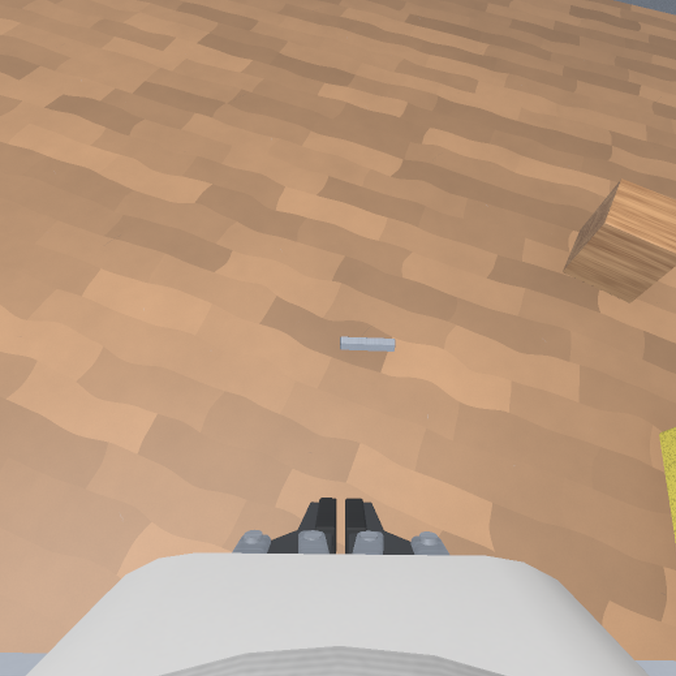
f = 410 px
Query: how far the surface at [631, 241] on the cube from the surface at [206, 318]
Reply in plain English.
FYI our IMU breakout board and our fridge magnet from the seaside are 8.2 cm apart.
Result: Straight-line distance, the surface at [631, 241] on the cube to the surface at [206, 318]: 28.9 cm.
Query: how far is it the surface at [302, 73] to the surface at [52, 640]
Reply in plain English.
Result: The direct distance between the surface at [302, 73] and the surface at [52, 640] works out to 49.1 cm.
